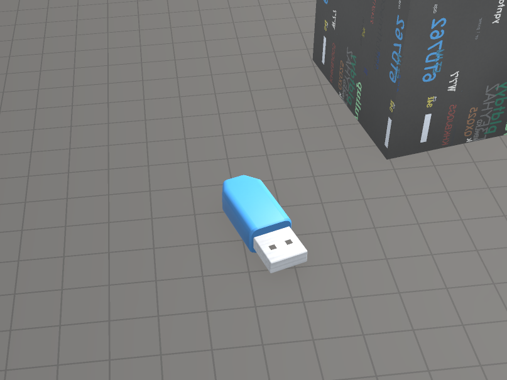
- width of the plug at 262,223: 0.6 inches
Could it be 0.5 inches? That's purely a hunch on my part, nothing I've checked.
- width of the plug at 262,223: 0.6 inches
